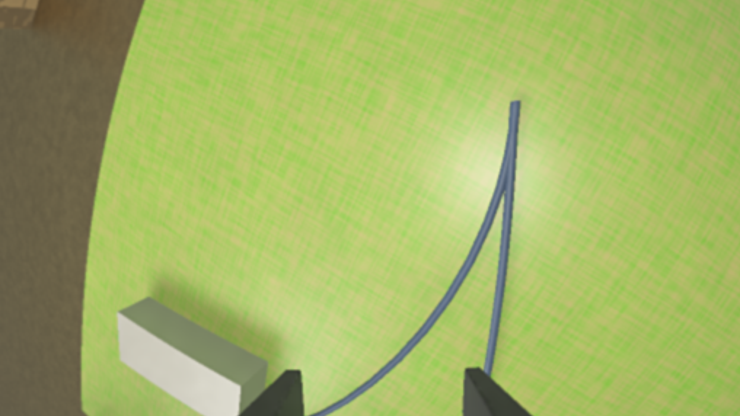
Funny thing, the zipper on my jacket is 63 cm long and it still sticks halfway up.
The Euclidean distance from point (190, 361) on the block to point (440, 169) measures 23 cm.
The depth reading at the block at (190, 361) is 31 cm.
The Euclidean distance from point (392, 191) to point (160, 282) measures 23 cm.
